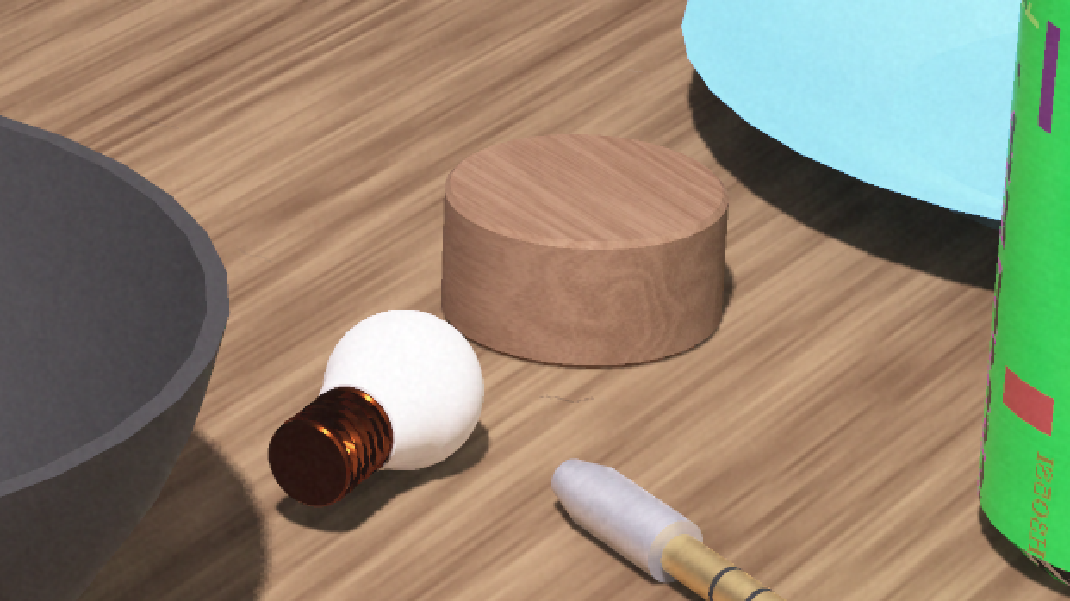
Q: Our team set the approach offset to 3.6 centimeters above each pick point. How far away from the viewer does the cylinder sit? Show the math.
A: Actual size ≈ 4.4 cm
Endpoints: (444, 246), (725, 255)
Size in pixels = √((725 - 444)² + (255 - 246)²) = 281 px
Focal length ≈ 4800 px
Depth = focal length · actual size / size in pixels = 4800 · 4.4 / 281 = 75.2 cm
